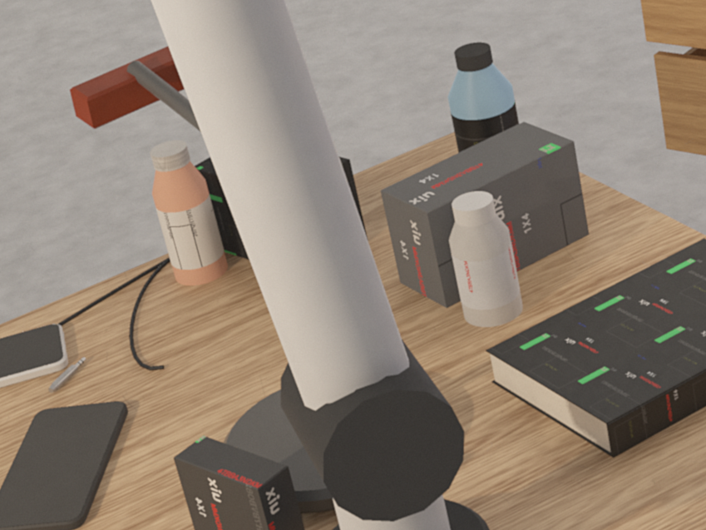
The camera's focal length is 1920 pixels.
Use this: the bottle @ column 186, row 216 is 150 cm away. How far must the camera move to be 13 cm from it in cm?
137 cm
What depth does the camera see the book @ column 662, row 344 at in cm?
about 126 cm
